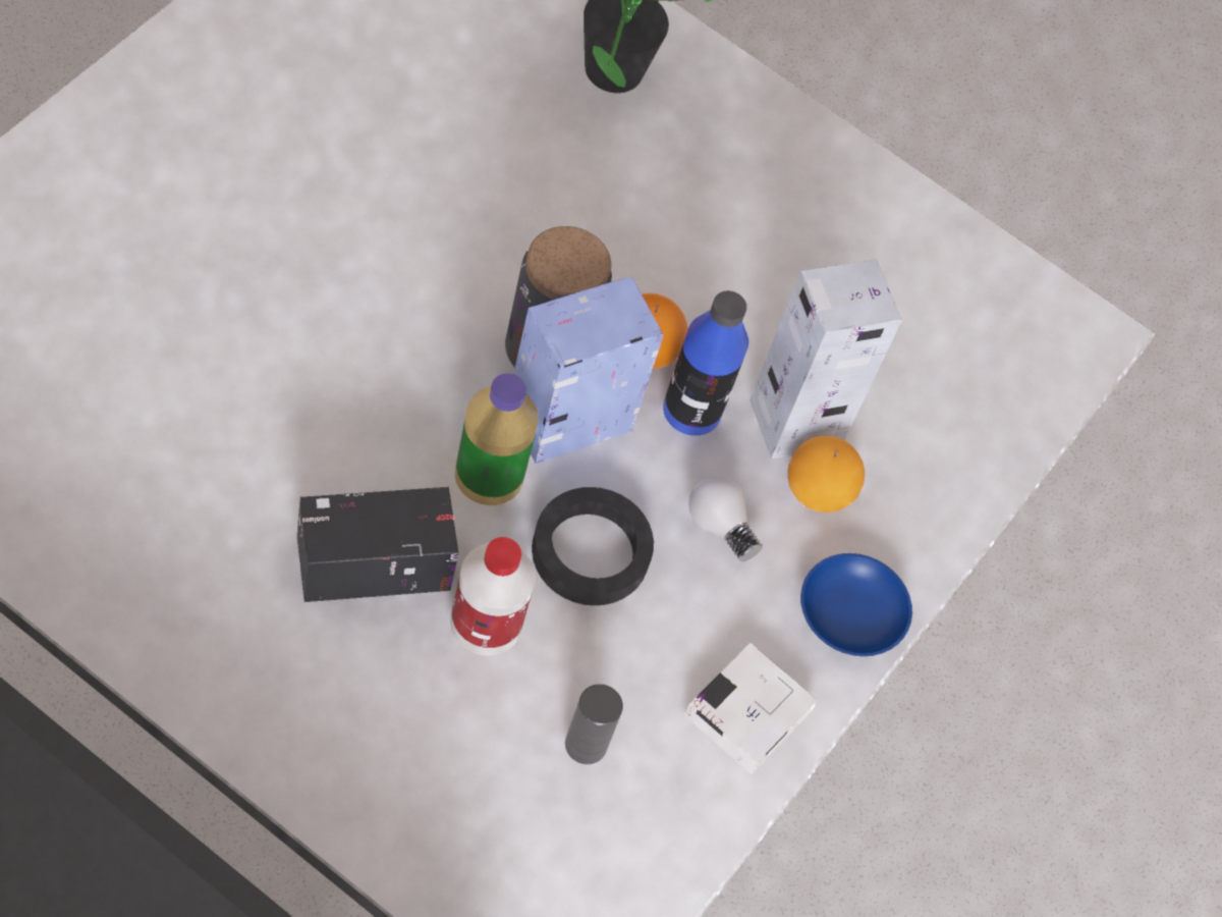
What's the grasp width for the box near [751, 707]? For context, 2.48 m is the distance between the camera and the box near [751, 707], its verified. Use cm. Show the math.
Distance from the camera = 248.0 cm, as given
Edge pixels: (716, 676), (785, 738)
Size in pixels = sqrt((785 - 716)^2 + (738 - 676)^2) = 93 px
Focal length ≈ 2300 px
Physical size = distance from the camera * size in pixels / focal length = 248.0 * 93 / 2300 = 10.0 cm
